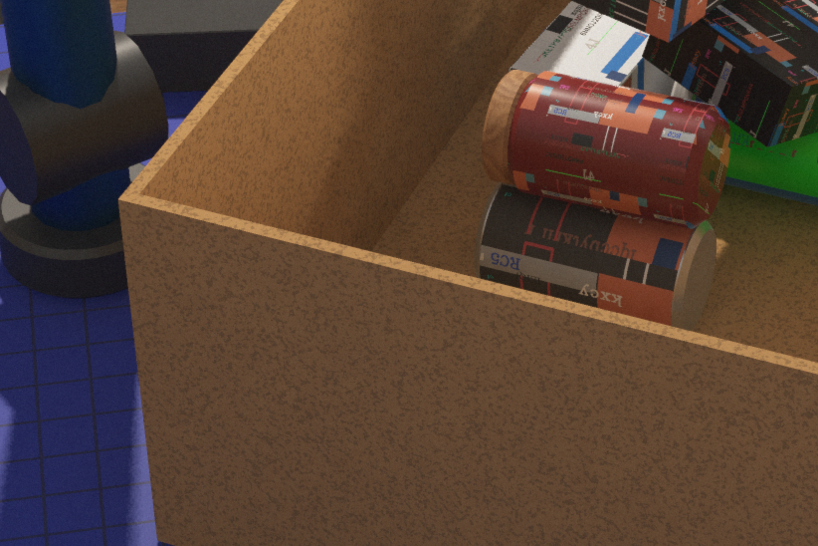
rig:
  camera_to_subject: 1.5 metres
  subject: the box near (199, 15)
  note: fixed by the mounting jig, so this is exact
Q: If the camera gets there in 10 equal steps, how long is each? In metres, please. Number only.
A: 0.15
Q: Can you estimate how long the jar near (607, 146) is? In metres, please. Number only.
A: 0.11
